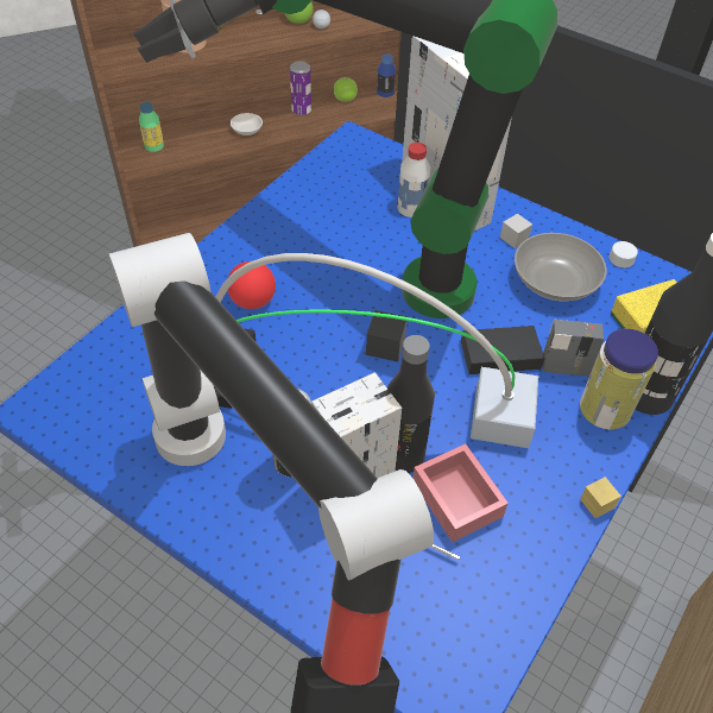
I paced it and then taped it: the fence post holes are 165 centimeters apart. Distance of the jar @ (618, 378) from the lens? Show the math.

Real size ≈ 7.1 cm
Opposite edges: (593, 366), (643, 391)
Size in pixels = √((643 - 593)² + (391 - 366)²) = 56 px
Focal length ≈ 820 px
Distance from the camera = focal length × real size / size in pixels = 820 × 7.1 / 56 = 104.0 cm
